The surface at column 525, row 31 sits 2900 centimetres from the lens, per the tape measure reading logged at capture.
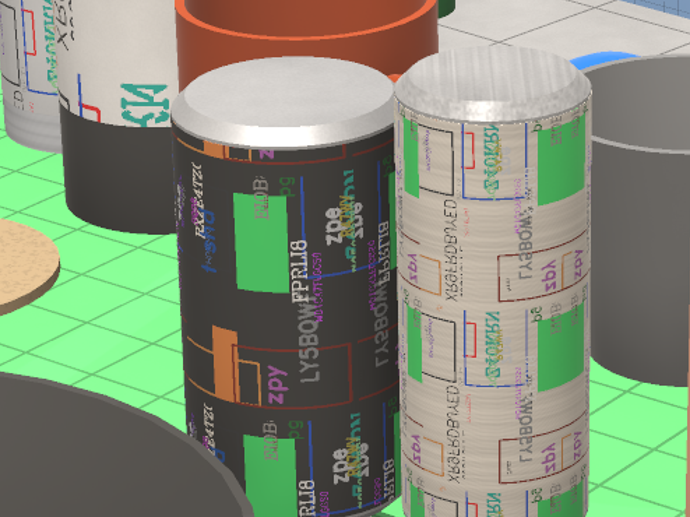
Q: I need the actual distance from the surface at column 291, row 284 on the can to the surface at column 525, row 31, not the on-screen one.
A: 46.2 centimetres
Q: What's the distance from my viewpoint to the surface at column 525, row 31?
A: It looks closer to 129.9 centimetres, so I'd double-check that 2900 centimetres.
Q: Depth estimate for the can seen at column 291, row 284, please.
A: 85.7 centimetres
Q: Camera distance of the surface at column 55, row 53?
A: 115.8 centimetres
